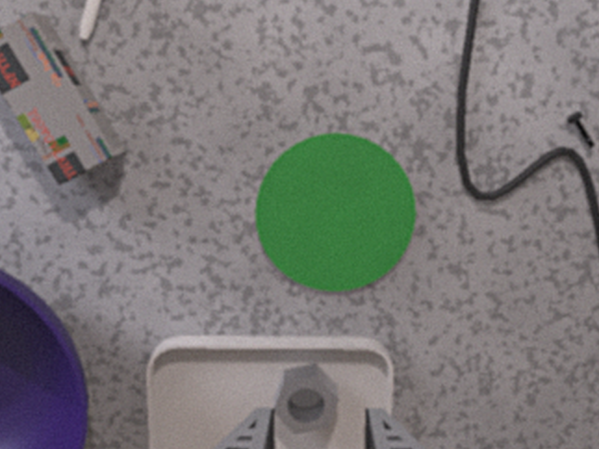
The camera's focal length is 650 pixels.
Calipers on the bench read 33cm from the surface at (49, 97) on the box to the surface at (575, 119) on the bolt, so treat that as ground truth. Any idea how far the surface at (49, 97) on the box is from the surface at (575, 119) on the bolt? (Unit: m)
In the real scene, the surface at (49, 97) on the box and the surface at (575, 119) on the bolt are separated by 0.33 meters, point to point.

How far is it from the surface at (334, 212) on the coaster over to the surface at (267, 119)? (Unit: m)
The direct distance between the surface at (334, 212) on the coaster and the surface at (267, 119) works out to 0.075 meters.

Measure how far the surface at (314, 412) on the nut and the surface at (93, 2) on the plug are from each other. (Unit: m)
The 3D distance between the surface at (314, 412) on the nut and the surface at (93, 2) on the plug comes to 0.306 meters.

